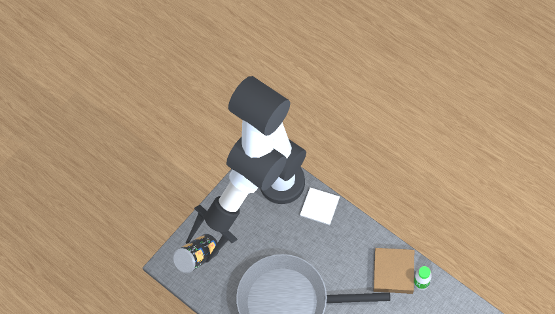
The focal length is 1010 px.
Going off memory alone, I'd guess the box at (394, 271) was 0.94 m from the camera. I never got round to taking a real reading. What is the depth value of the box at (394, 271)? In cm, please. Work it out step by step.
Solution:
Real span ≈ 10.5 cm
Opposite edges: (374, 270), (414, 271)
Span in pixels = √((414 - 374)² + (271 - 270)²) = 40 px
Distance = focal length · real span / span in pixels = 1010 · 10.5 / 40 = 265.1 cm
